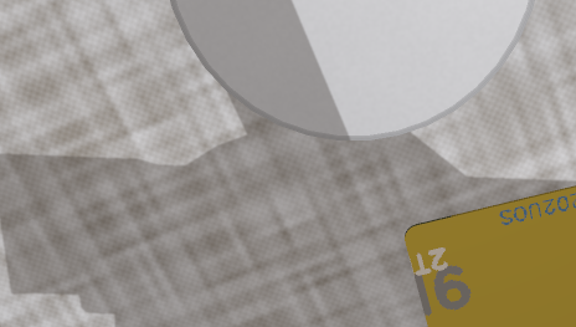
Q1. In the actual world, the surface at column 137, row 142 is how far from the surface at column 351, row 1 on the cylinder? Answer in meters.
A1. 0.075 m

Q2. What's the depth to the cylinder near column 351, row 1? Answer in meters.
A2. 0.107 m

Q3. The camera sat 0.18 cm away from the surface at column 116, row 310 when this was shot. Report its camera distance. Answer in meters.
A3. It looks closer to 0.182 m, so I'd double-check that 0.18 cm.

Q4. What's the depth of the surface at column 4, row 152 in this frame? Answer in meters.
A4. 0.171 m

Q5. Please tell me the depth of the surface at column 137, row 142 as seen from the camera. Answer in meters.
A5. 0.168 m

